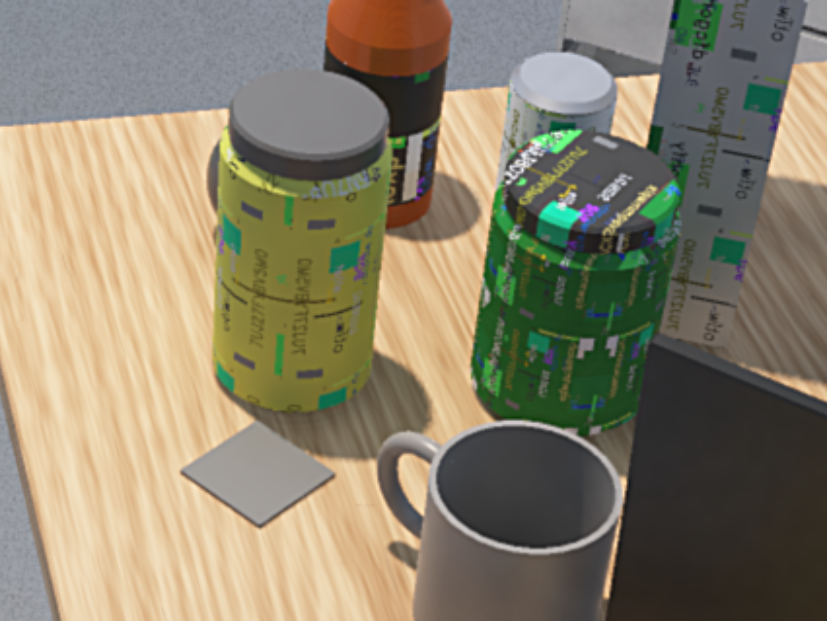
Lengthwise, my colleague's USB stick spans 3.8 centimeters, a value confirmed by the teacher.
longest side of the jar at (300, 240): 16.4 centimeters
